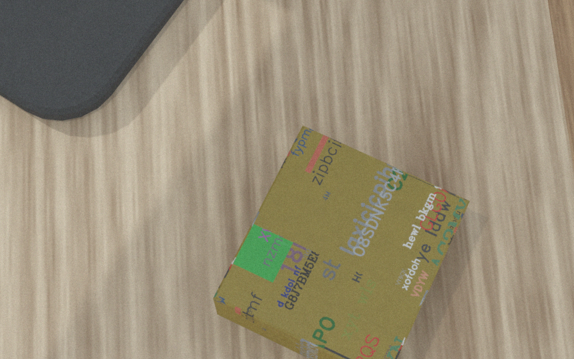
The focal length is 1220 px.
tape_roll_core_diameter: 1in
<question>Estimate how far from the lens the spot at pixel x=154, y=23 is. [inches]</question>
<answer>20</answer>
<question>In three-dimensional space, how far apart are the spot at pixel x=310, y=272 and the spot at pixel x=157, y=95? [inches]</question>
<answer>4</answer>
